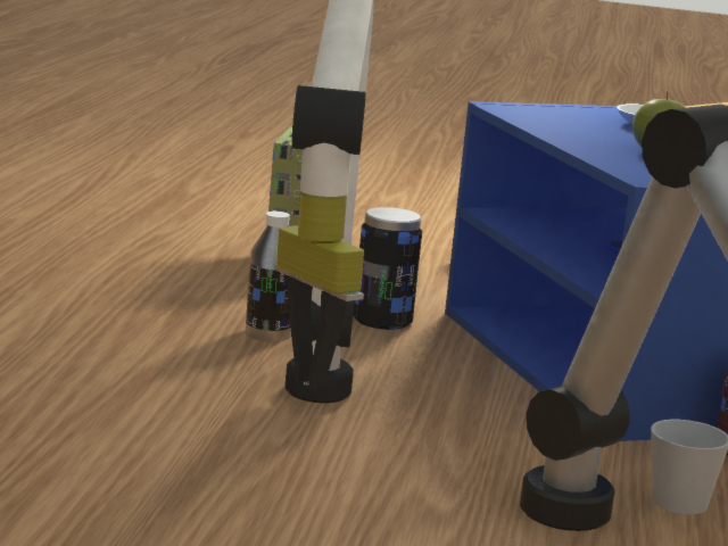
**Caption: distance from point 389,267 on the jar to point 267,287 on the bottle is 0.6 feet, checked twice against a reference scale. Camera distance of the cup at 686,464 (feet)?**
5.7 feet.

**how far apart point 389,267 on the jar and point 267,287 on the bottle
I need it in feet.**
0.6 feet.

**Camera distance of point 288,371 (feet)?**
6.5 feet.

